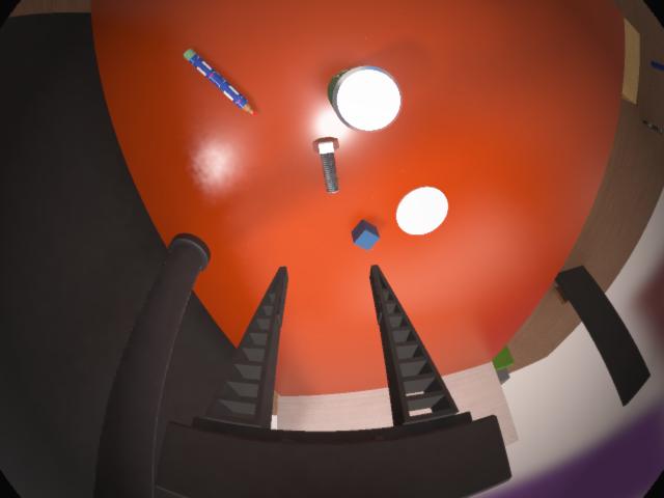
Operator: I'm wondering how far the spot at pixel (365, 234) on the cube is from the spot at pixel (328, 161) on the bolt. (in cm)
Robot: 13.8
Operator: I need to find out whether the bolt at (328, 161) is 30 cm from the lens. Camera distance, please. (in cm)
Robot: 32.9
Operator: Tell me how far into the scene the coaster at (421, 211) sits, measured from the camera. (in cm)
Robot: 41.2
